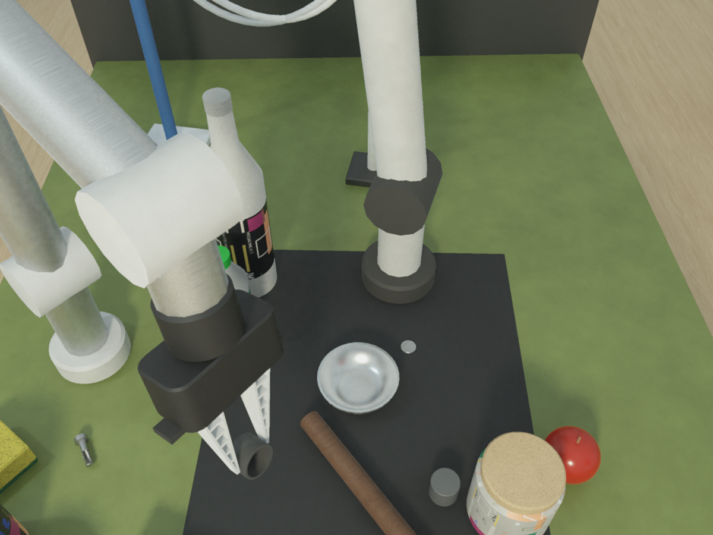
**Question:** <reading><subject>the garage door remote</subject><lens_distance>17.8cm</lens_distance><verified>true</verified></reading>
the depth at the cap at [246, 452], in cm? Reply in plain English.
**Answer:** 58cm, roughly.

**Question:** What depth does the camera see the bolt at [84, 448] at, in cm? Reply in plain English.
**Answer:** 75.7cm.

